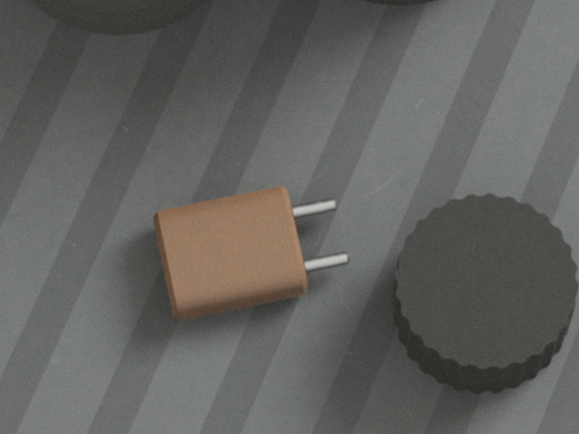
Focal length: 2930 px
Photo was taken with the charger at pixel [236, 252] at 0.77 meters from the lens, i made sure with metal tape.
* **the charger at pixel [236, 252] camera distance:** 0.77 meters
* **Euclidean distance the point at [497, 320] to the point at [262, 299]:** 0.064 meters
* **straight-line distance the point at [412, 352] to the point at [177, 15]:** 0.115 meters
